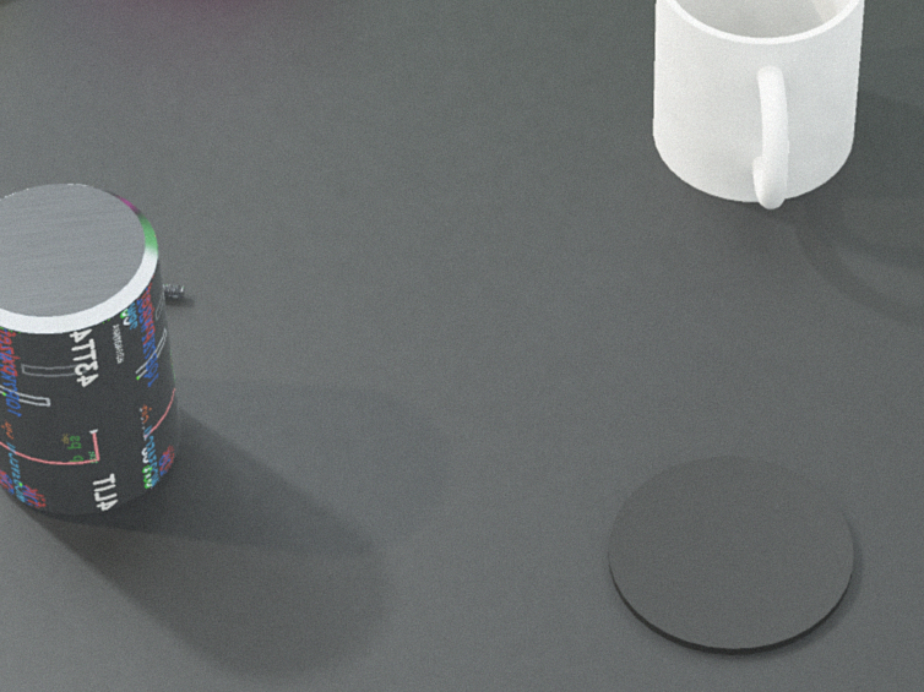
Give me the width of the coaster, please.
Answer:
0.09 m
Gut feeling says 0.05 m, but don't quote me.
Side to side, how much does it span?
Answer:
0.09 m
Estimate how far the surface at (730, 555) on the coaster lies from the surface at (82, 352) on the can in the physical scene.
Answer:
0.25 m
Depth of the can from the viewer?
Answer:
1.27 m
